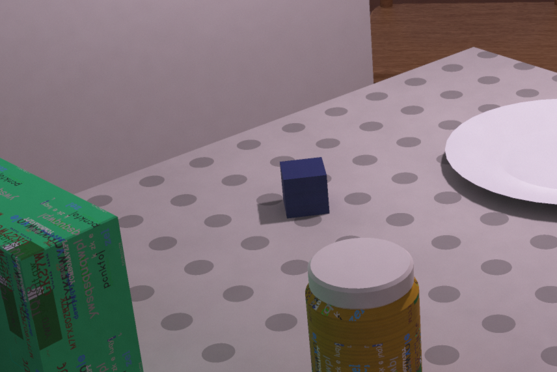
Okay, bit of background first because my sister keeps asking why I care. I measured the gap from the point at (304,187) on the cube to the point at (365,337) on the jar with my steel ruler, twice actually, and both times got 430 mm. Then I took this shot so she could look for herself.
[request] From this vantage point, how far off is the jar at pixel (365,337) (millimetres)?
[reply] 926
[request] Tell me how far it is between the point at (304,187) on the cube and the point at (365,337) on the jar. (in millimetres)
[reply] 430
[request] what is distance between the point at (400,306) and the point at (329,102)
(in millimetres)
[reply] 764
